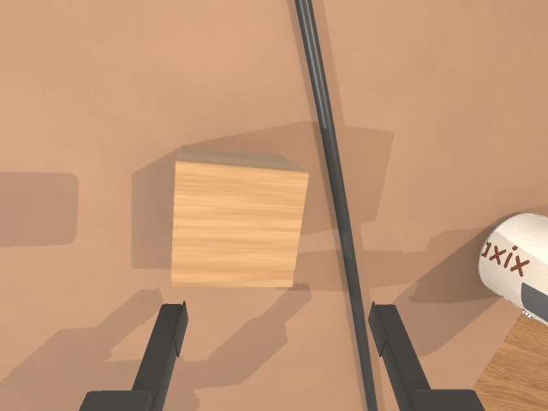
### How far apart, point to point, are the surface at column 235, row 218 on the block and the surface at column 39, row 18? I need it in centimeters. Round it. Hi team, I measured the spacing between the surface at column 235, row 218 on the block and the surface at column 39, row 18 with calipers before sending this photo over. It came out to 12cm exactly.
12

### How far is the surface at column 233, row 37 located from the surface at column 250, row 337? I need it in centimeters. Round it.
17

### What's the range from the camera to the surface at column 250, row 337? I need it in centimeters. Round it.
21

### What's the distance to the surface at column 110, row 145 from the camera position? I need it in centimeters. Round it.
16

